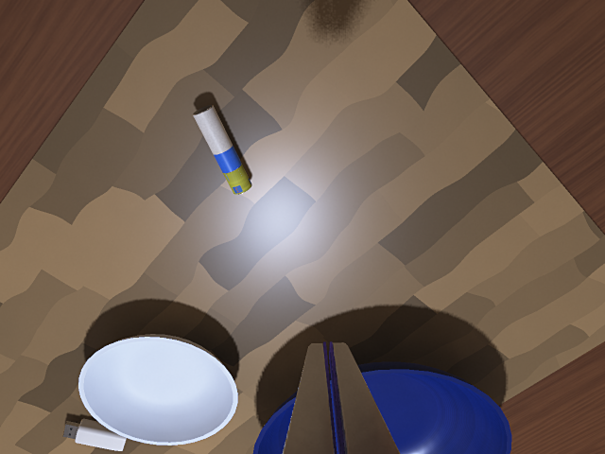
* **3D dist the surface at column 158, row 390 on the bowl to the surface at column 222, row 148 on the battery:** 18cm
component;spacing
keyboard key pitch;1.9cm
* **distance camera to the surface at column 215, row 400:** 30.5cm
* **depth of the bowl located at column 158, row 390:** 30.7cm
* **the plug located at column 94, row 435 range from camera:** 31.9cm
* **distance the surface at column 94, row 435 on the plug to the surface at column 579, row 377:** 33.7cm
